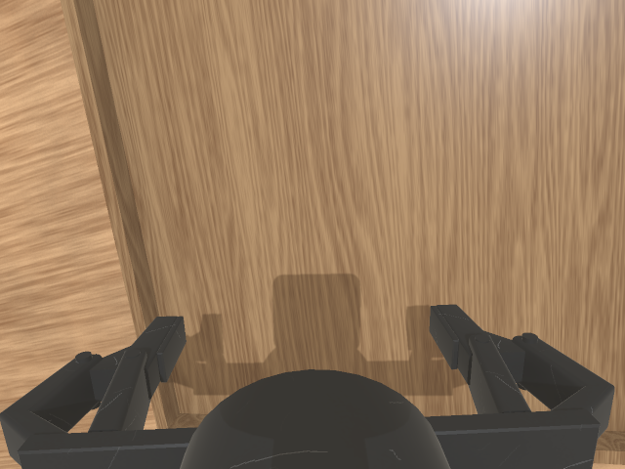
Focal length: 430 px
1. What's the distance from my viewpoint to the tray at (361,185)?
Approximately 205 millimeters
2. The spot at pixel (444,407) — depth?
Approximately 224 millimeters
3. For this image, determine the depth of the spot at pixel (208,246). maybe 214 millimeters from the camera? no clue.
Approximately 231 millimeters
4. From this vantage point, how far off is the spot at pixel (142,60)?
Approximately 213 millimeters
